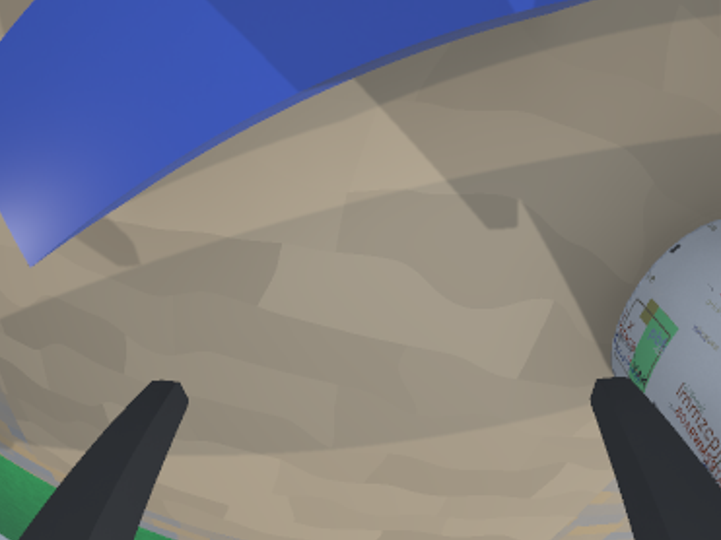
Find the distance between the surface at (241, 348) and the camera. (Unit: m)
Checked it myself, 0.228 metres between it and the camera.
0.228 metres.
